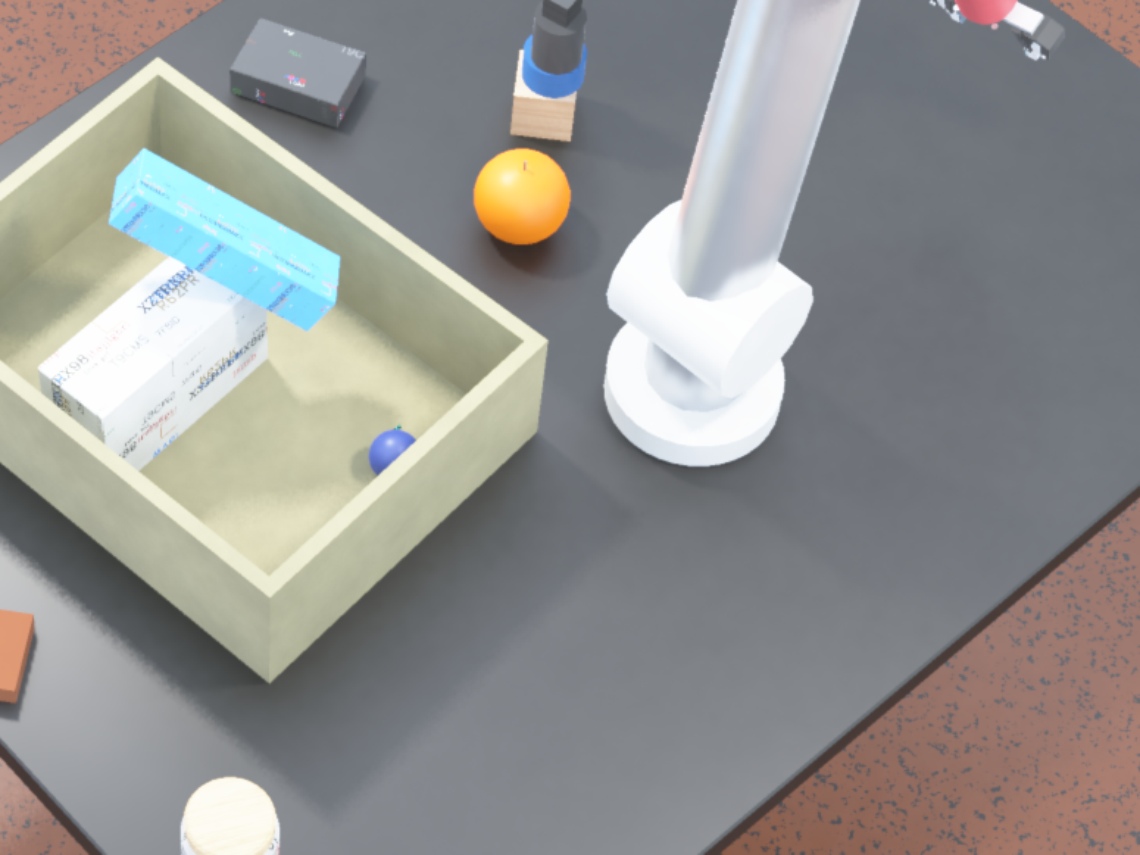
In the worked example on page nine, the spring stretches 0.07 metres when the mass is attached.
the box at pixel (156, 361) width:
0.16 metres
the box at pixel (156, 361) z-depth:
2.4 metres
